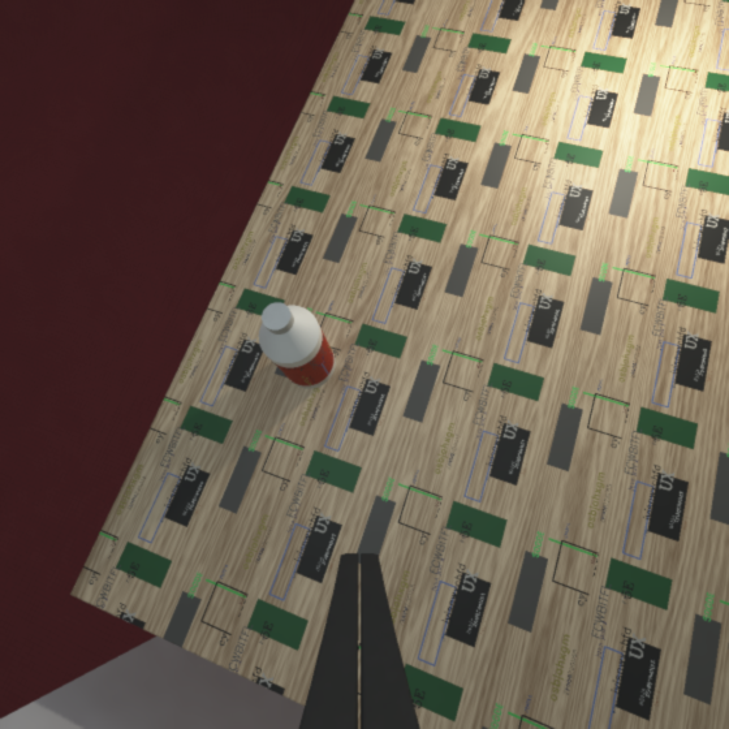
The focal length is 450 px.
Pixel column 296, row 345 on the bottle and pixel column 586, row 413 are 36 centimetres apart.
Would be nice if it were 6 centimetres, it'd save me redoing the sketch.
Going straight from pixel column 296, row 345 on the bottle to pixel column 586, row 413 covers 36 centimetres.
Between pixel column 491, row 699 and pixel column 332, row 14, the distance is 203 centimetres.
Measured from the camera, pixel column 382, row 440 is 57 centimetres away.
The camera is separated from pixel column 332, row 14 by 165 centimetres.
